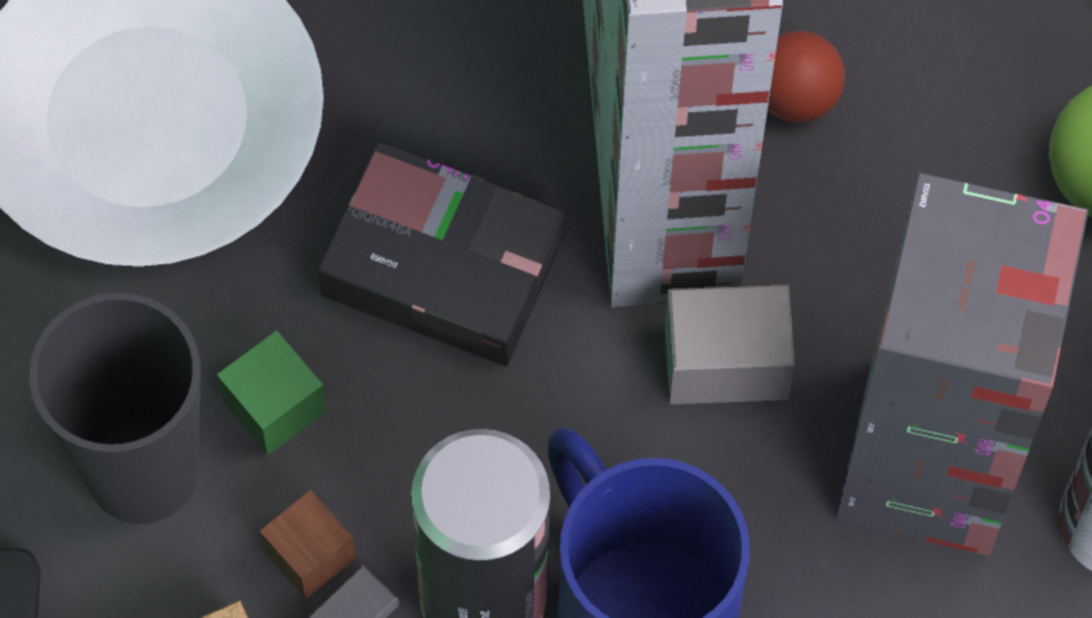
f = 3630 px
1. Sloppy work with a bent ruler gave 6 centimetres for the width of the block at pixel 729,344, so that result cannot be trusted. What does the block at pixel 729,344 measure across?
5 centimetres
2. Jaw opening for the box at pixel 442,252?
9 centimetres
